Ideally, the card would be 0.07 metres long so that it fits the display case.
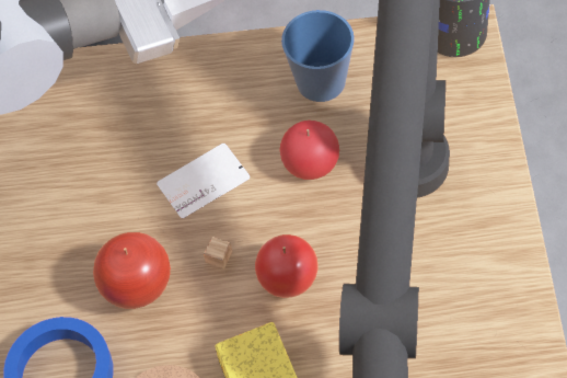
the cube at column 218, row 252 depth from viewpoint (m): 1.47
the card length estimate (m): 0.08
